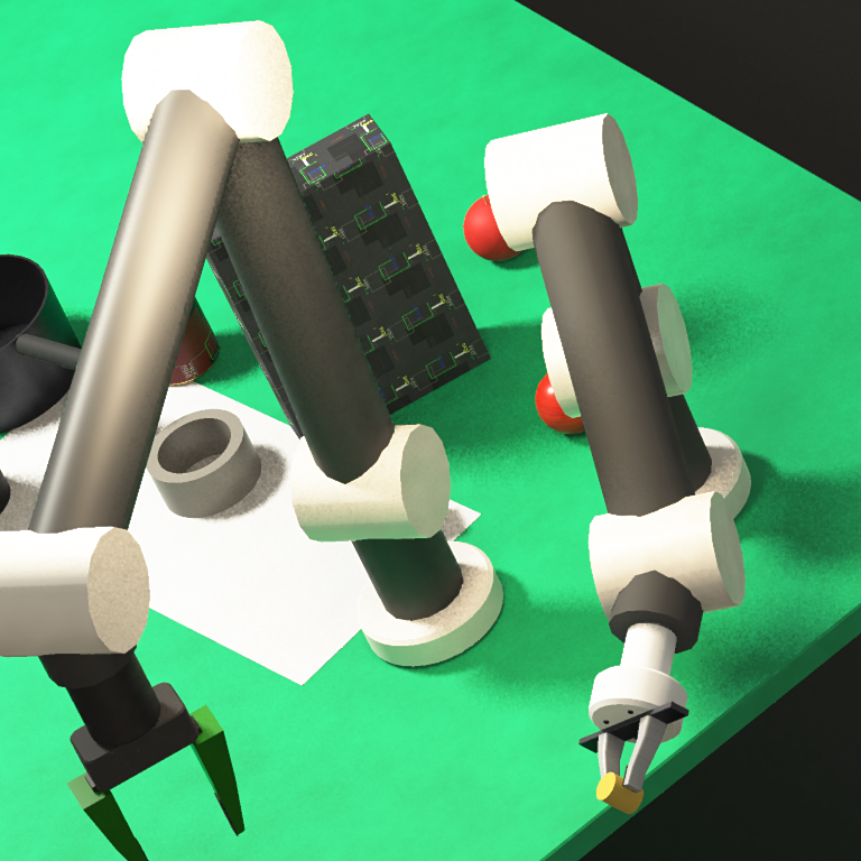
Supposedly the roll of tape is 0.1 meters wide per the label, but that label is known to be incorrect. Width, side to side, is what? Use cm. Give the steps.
Depth ≈ 505.1 cm
Edge pixels: (156, 487), (250, 439)
Span in pixels = sqrt((250 - 156)^2 + (487 - 439)^2) = 106 px
Focal length ≈ 5270 px
Physical span = depth * span in pixels / focal length = 505.1 * 106 / 5270 = 10.2 cm
